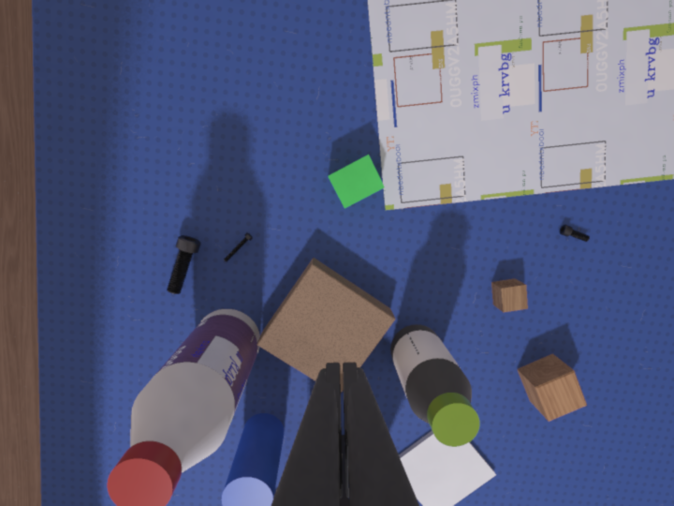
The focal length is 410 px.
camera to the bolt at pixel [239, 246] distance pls 347 mm.
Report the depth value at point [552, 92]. 335 mm.
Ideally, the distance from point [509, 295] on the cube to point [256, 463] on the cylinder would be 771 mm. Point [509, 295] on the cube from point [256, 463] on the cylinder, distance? 243 mm.
